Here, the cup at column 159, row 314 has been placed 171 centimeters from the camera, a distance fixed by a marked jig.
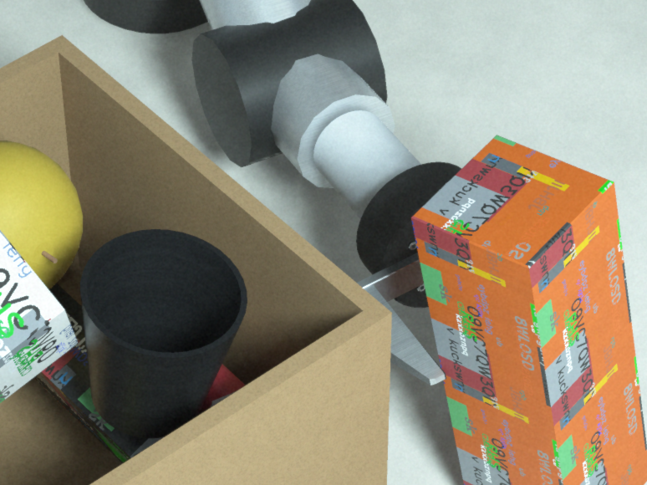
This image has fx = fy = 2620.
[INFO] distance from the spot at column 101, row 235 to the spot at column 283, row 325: 22 centimeters
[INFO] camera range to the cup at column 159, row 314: 171 centimeters
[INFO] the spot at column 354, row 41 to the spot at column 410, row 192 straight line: 19 centimeters
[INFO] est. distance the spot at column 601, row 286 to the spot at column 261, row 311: 24 centimeters
